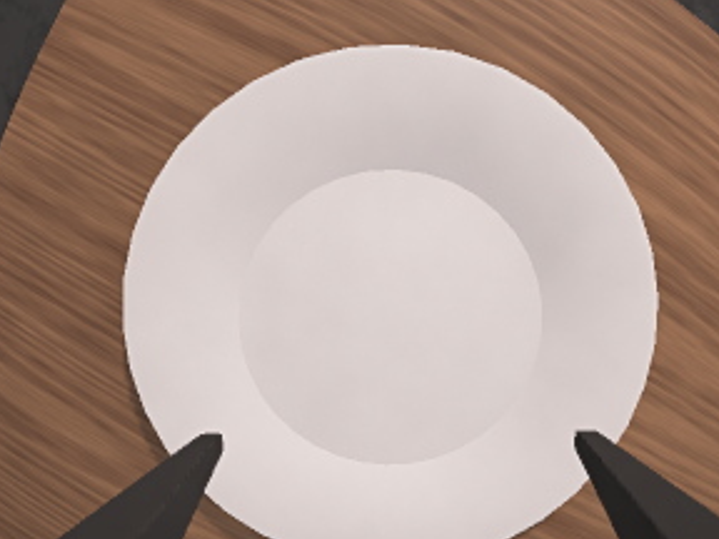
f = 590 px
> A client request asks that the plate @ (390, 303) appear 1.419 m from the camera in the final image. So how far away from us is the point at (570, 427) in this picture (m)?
~0.22 m
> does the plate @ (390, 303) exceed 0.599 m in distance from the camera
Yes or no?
no
